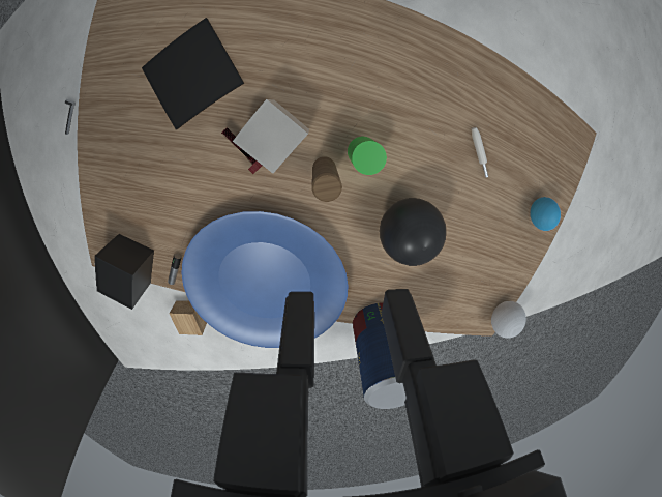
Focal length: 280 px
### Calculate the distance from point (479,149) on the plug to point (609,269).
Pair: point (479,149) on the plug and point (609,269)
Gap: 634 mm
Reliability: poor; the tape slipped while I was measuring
473 mm

